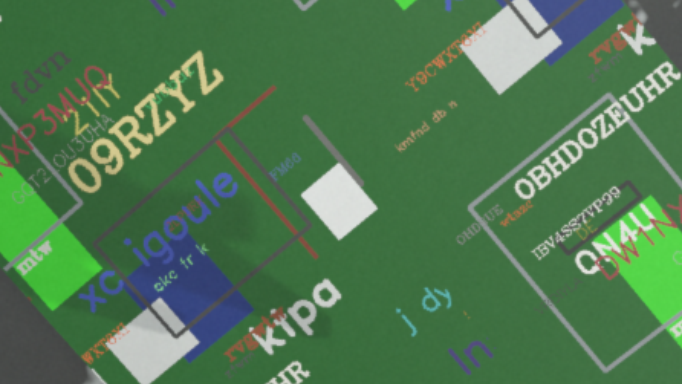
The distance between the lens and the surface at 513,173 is 6.8 in.
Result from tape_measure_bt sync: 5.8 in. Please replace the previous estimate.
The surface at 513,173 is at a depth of 5.8 in.
